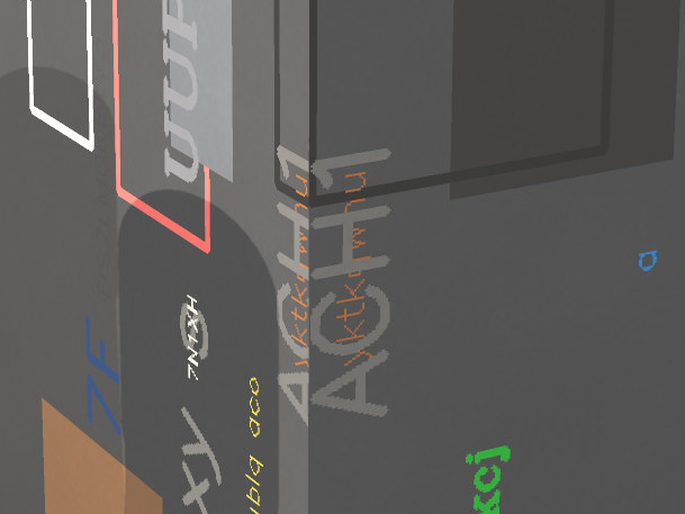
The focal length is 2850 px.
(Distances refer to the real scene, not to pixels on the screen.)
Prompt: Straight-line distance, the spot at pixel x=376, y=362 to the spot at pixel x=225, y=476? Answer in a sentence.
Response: The 3D distance between the spot at pixel x=376, y=362 and the spot at pixel x=225, y=476 comes to 1in.

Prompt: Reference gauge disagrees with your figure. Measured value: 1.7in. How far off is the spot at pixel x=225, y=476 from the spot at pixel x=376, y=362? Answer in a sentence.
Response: The direct distance between the spot at pixel x=376, y=362 and the spot at pixel x=225, y=476 works out to 1.7in.

